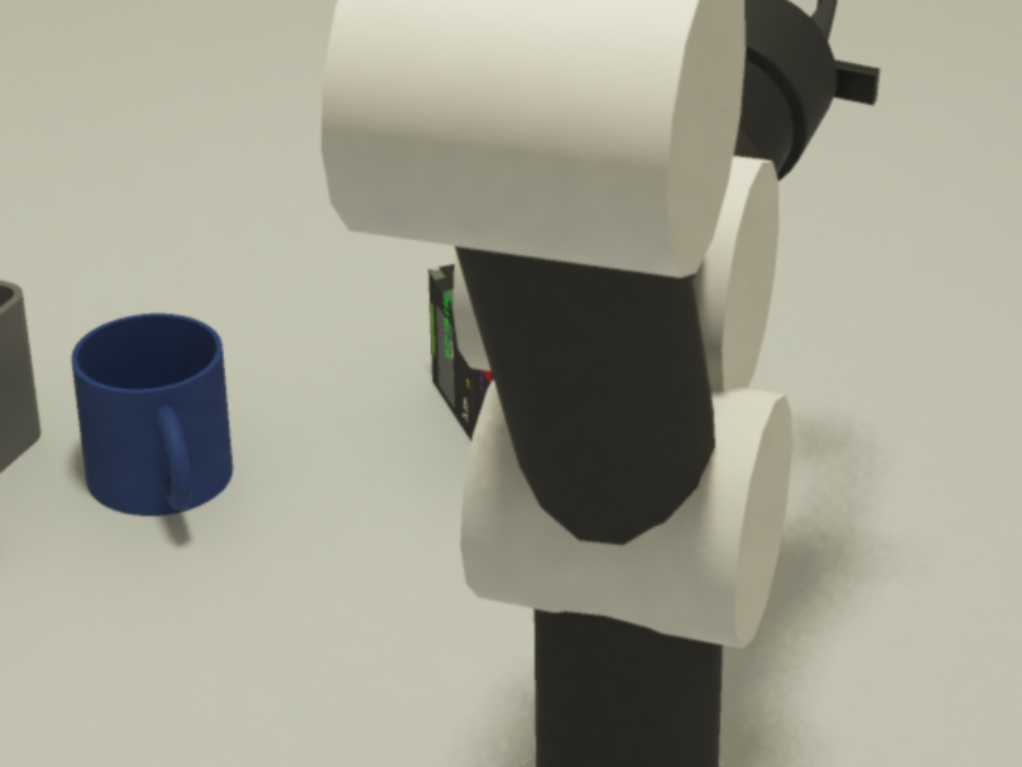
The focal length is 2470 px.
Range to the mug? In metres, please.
1.25 metres
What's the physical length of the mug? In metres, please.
0.11 metres
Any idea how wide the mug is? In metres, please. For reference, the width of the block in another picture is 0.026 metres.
0.08 metres
